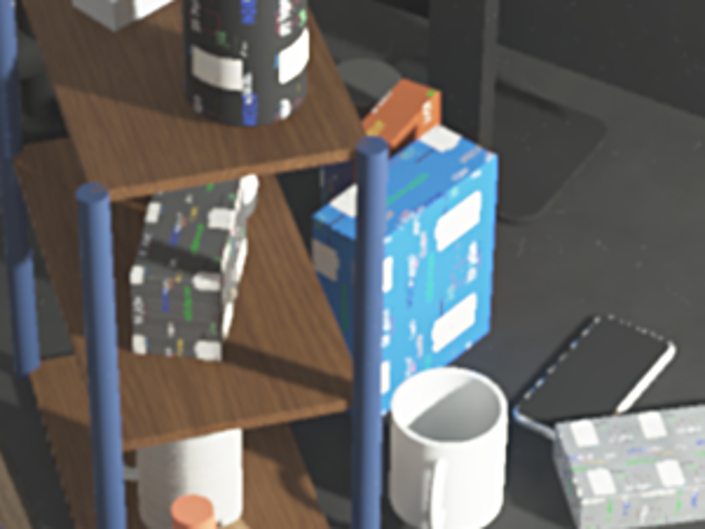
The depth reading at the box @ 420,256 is 2.6m.
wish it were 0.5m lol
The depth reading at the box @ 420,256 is 2.6m.
